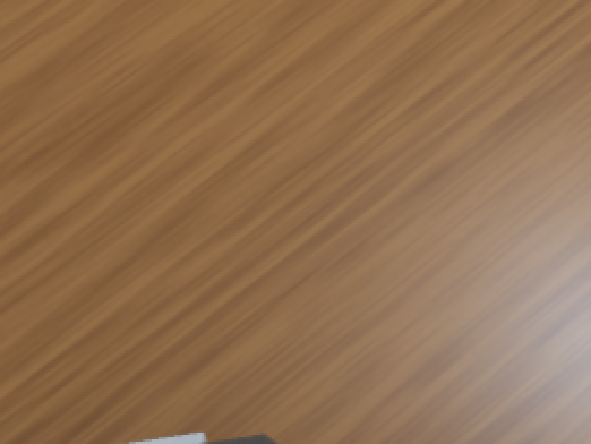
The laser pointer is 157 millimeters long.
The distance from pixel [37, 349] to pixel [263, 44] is 50 millimeters.
